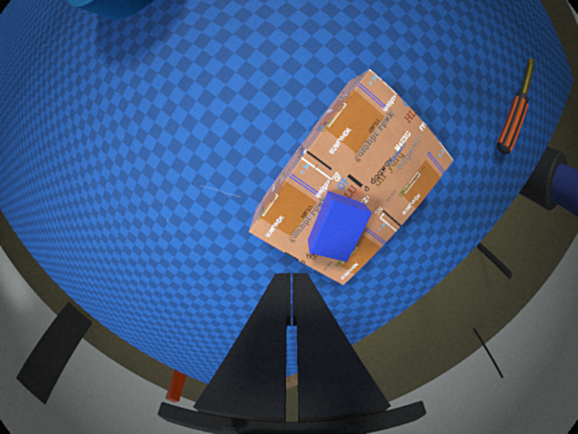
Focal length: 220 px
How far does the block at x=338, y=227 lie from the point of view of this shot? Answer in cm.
11.4 cm

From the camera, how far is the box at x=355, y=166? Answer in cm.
11.6 cm

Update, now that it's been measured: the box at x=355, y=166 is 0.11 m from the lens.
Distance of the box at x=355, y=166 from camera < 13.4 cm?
Yes

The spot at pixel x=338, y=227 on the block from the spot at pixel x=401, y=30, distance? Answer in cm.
15.1 cm

